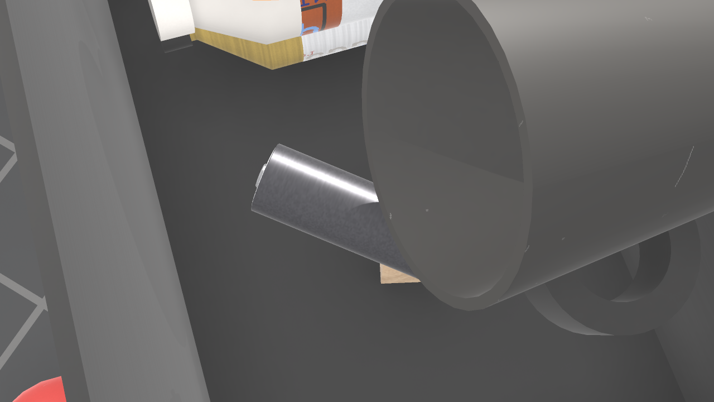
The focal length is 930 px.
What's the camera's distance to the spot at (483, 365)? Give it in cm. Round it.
40 centimetres
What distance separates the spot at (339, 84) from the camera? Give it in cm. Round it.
44 centimetres
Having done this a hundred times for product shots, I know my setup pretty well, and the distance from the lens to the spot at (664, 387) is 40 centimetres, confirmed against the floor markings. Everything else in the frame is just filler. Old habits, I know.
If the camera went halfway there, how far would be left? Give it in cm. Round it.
20 centimetres
